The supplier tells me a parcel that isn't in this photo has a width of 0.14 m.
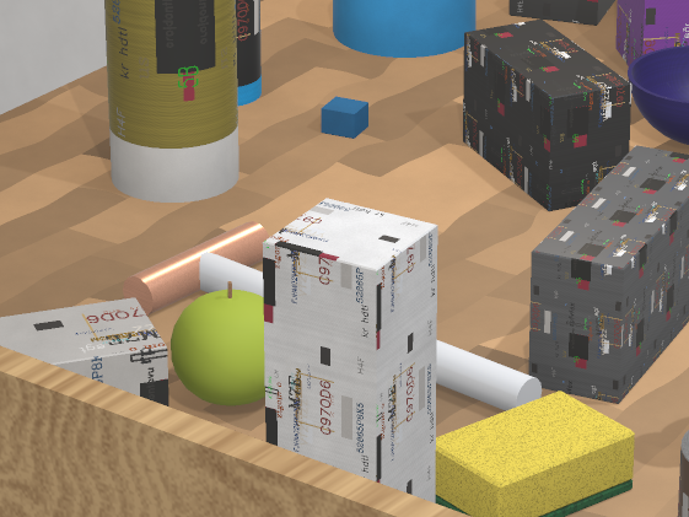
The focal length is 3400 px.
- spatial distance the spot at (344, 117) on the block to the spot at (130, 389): 0.48 m.
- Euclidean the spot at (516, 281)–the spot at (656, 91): 0.29 m.
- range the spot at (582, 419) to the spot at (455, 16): 0.66 m.
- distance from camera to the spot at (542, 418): 1.95 m.
